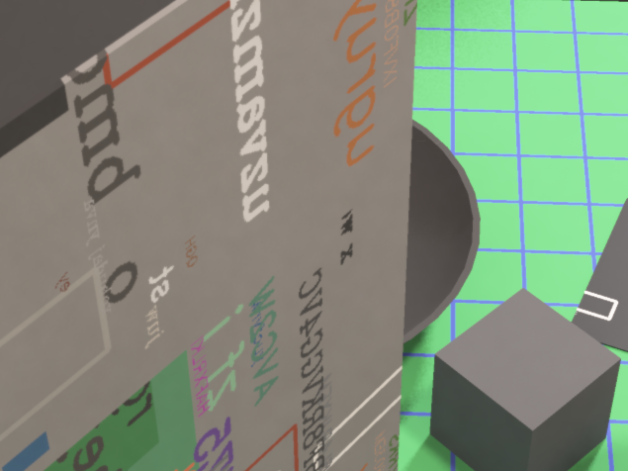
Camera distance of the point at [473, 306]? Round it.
66 cm.
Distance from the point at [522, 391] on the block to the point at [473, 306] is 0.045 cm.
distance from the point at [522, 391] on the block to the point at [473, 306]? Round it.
0.045 cm can't be right. It looks like about 10 cm.
